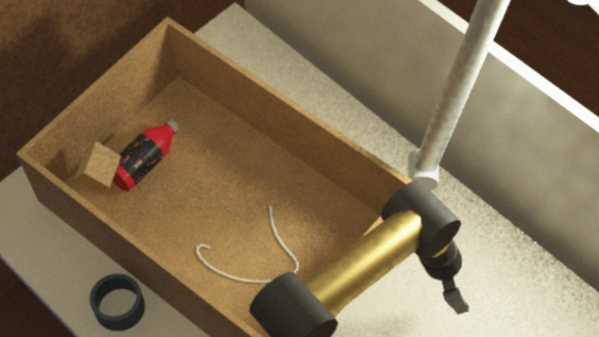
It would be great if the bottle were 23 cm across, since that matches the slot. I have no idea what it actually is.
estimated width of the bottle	6 cm
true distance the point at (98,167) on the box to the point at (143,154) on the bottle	11 cm
